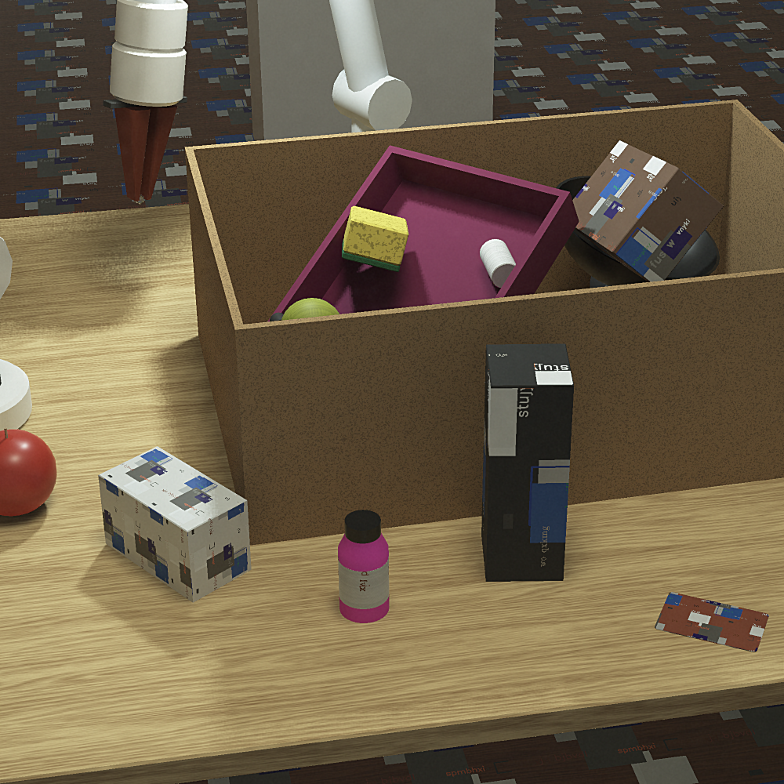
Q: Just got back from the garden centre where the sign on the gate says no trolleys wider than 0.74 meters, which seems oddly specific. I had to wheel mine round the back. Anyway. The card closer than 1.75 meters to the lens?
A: yes
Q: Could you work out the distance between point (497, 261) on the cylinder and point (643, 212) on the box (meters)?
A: 0.15
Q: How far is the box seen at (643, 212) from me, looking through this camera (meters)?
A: 1.58
